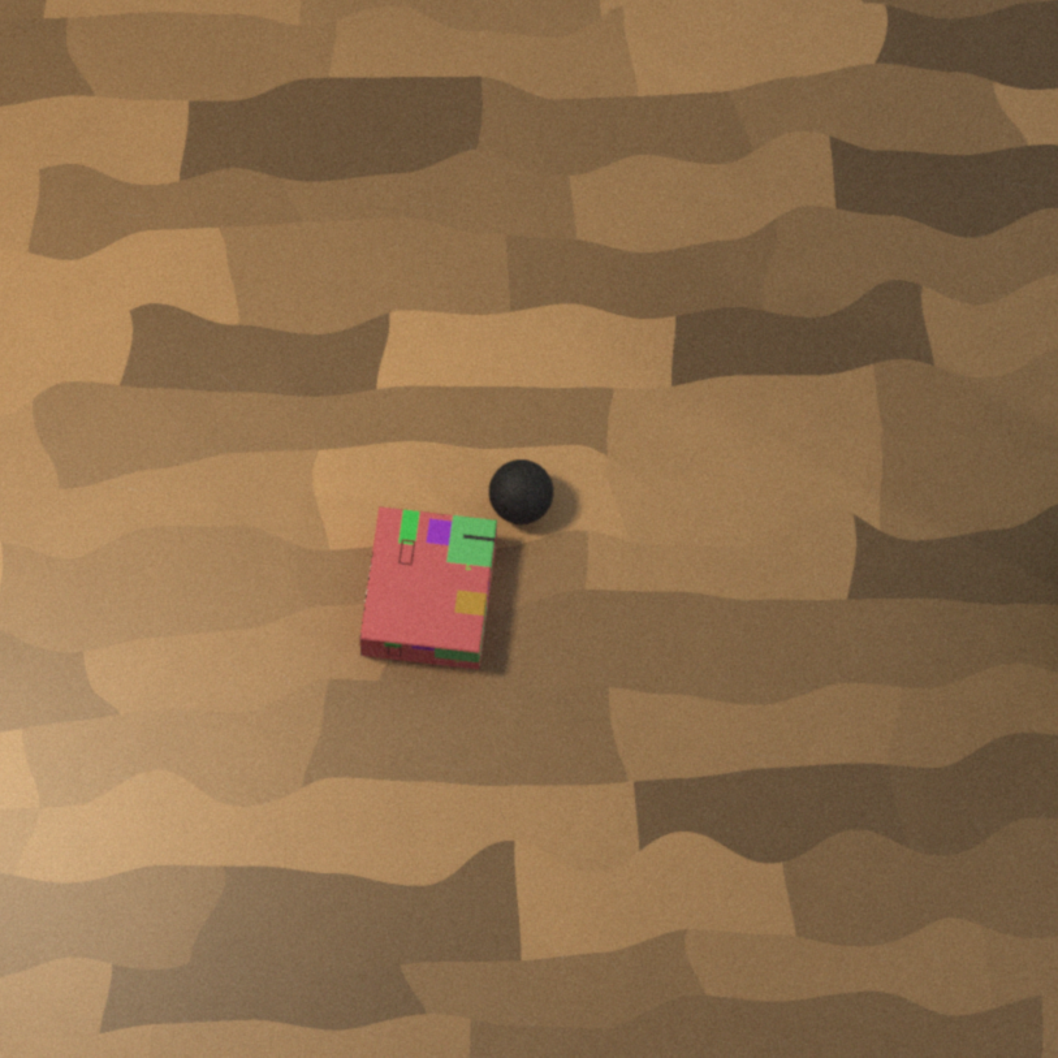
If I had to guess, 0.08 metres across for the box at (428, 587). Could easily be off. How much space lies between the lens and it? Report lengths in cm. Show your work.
Physical size ≈ 7.3 cm
Edges: (368, 579), (488, 595)
Size in the image = sqrt((488 - 368)^2 + (595 - 579)^2) = 121 px
Focal length ≈ 4260 px
Depth = focal length * physical size / size in the image = 4260 * 7.3 / 121 = 257.0 cm
